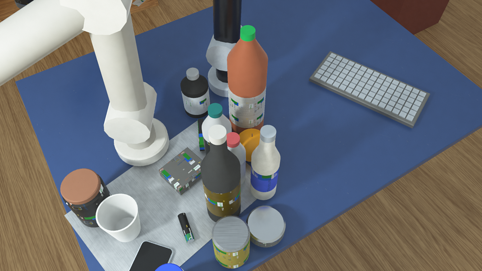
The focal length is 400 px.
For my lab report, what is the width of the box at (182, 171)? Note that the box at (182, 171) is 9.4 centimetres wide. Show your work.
Real size ≈ 9.4 cm (as stated)
There's nothing to calculate: the width is 9.4 cm.
